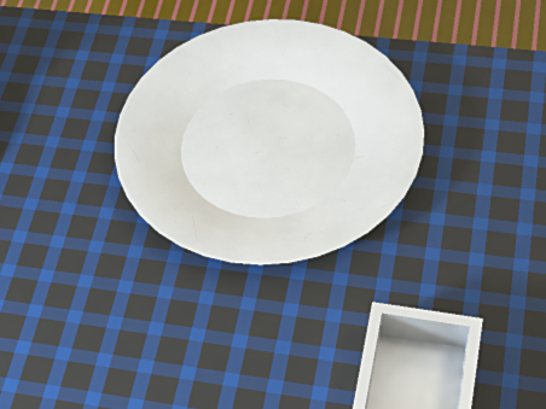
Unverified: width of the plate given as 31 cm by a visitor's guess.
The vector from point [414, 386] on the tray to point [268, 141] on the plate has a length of 21.9 cm.
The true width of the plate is 22 cm.
